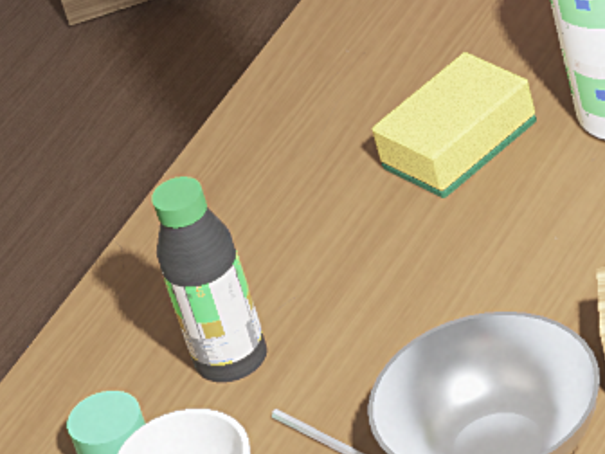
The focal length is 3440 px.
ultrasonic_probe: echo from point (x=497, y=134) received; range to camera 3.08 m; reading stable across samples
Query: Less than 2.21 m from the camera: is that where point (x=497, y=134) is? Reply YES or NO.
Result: NO
